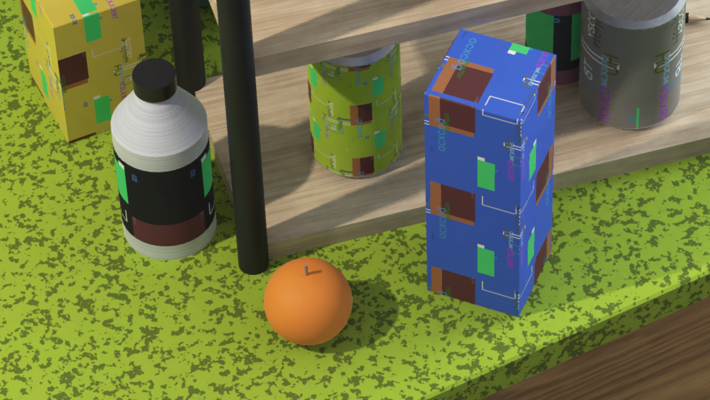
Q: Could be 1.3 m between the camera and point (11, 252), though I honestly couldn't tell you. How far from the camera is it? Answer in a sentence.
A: The depth of point (11, 252) is 2.3 m.
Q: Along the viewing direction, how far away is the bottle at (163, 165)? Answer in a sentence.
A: The distance between the lens and the bottle at (163, 165) is 2.22 m.
